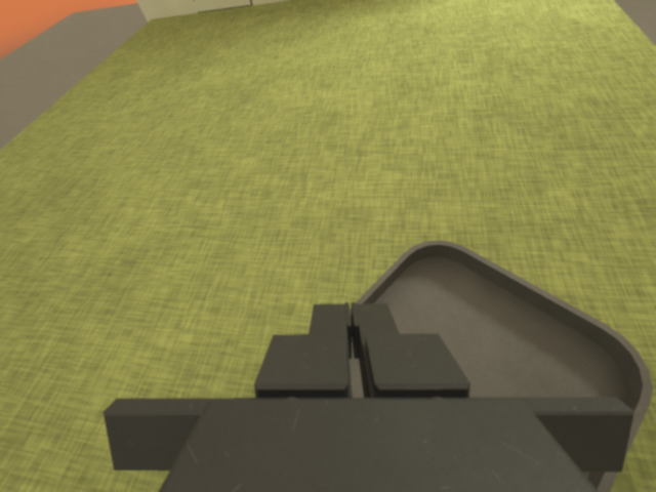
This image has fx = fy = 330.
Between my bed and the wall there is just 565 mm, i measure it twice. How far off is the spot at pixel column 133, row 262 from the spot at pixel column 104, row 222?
Roughly 73 mm.
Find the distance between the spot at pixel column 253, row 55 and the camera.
Roughly 493 mm.
